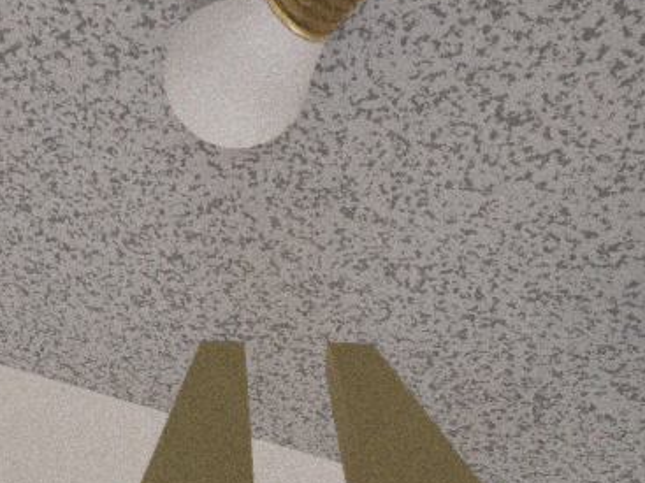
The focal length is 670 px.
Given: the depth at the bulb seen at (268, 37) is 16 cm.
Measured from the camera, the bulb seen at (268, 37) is 16 cm away.
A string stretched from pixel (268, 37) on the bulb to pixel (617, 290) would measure 15 cm.
